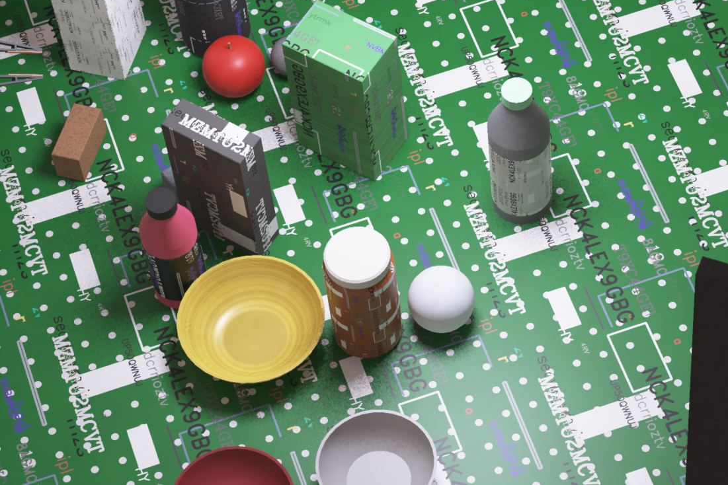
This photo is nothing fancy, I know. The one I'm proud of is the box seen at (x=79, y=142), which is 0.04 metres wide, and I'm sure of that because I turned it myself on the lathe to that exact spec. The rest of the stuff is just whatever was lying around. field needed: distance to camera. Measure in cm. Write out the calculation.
Actual size = 4.0 cm, as given
Opposite edges: (60, 134), (98, 150)
Apparent size = √((98 - 60)² + (150 - 134)²) = 41 px
Focal length ≈ 2700 px
Depth = focal length × actual size / apparent size = 2700 × 4.0 / 41 = 263.4 cm
